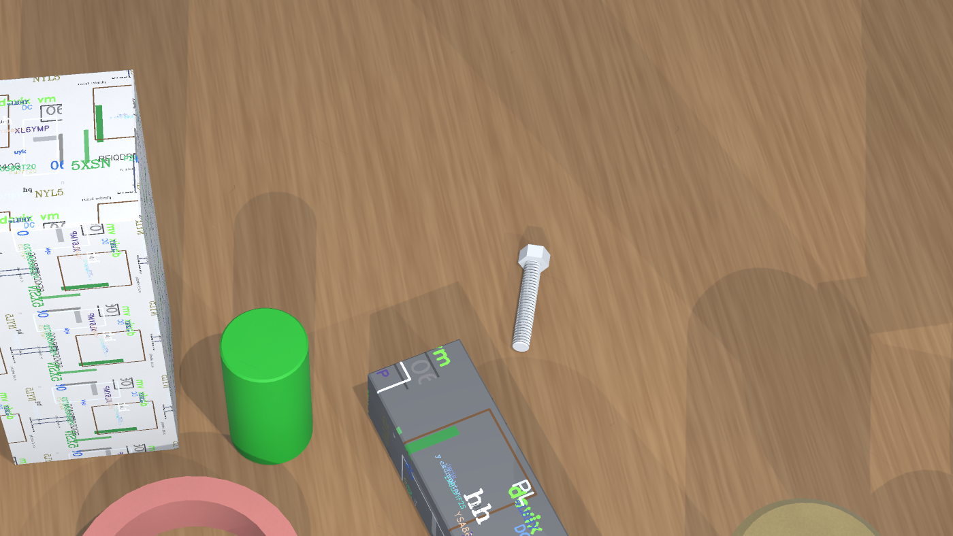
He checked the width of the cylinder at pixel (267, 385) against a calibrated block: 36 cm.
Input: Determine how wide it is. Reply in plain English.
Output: That 36 cm doesn't fit this picture. I'd estimate 36 mm.
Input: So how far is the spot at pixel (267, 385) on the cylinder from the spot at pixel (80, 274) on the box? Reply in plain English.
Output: 100 mm or so.
